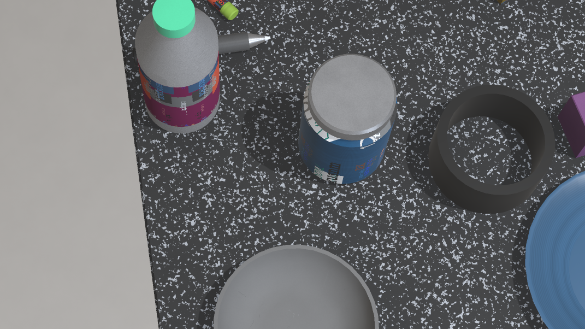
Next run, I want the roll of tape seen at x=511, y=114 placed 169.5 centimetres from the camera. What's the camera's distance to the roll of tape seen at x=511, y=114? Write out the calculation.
Actual span ≈ 8.9 cm
Edge pixels: (438, 123), (543, 175)
Apparent span = √((543 - 438)² + (175 - 123)²) = 117 px
Focal length ≈ 1240 px
Depth = focal length × actual span / apparent span = 1240 × 8.9 / 117 = 94.3 cm
